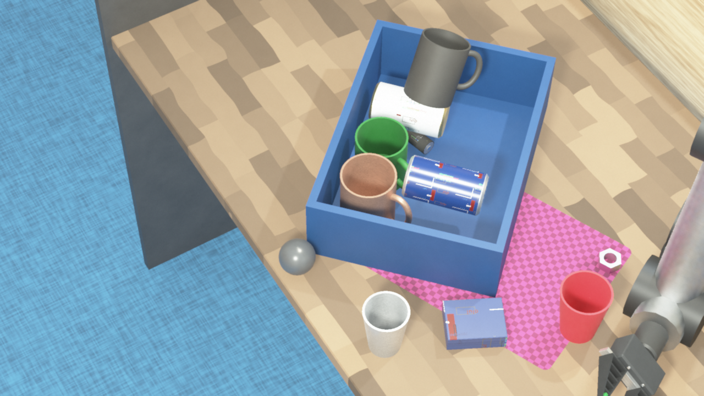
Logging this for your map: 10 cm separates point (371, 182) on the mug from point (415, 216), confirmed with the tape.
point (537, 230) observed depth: 253 cm
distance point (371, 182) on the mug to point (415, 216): 10 cm
